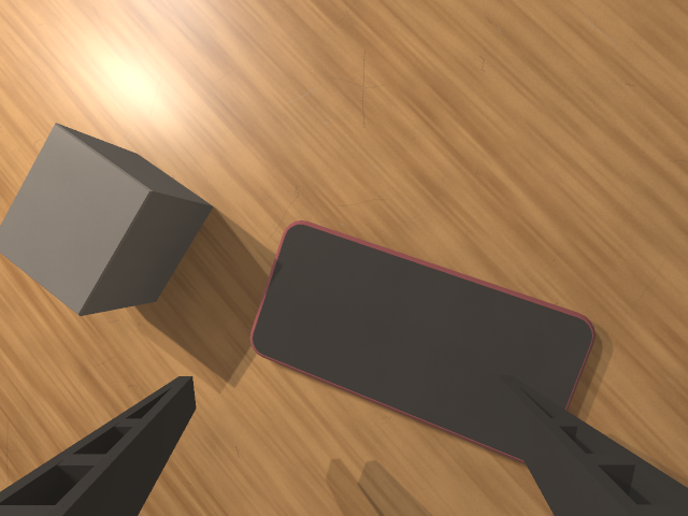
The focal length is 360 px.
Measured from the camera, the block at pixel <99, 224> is 139 millimeters away.
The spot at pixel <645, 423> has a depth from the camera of 150 millimeters.
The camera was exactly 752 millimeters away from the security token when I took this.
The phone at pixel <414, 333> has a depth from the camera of 157 millimeters.
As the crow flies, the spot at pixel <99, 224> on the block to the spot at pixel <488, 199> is 162 millimeters.
